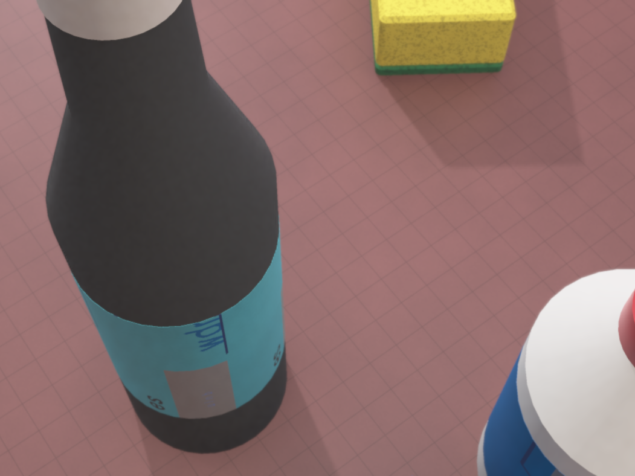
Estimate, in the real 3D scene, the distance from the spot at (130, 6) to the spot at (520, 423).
17.6 centimeters.
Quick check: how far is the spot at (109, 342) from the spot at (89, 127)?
9.8 centimeters.
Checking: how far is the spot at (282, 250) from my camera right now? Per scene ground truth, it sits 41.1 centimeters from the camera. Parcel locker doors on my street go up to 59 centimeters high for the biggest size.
41.1 centimeters.
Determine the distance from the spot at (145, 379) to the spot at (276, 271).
5.6 centimeters.
